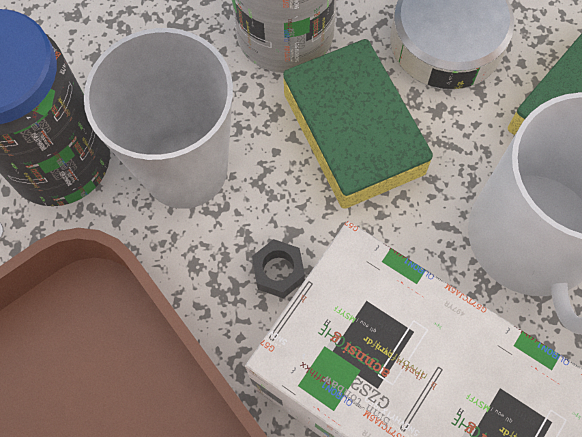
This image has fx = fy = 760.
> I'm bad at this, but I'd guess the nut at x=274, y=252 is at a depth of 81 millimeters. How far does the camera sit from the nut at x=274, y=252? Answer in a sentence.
The range from the camera to the nut at x=274, y=252 is 503 millimeters.
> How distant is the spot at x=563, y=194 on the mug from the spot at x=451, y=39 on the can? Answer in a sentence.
Going straight from the spot at x=451, y=39 on the can to the spot at x=563, y=194 on the mug covers 132 millimeters.
